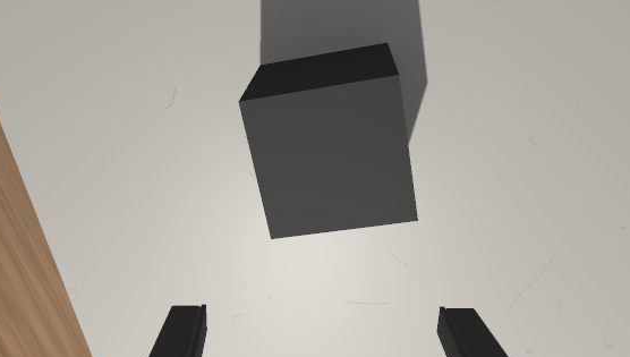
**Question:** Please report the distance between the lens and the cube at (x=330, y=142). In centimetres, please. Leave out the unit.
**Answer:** 19

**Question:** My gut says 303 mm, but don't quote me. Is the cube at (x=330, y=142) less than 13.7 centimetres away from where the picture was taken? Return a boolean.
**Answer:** False

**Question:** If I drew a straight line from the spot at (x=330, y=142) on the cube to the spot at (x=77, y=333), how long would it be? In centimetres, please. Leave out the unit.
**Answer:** 19.5

